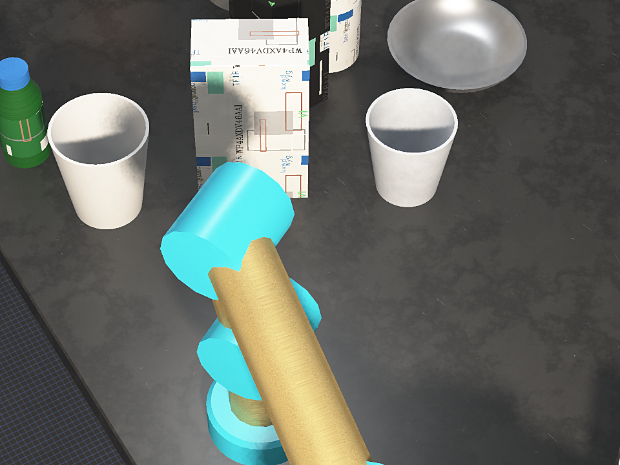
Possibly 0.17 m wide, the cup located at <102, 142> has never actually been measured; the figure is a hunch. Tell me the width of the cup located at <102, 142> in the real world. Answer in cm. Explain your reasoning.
Depth ≈ 138.3 cm
Endpoints: (56, 161), (145, 161)
Span in pixels = 145 - 56 = 89 px
Focal length ≈ 1560 px
Physical span = depth · span in pixels / focal length = 138.3 · 89 / 1560 = 7.9 cm
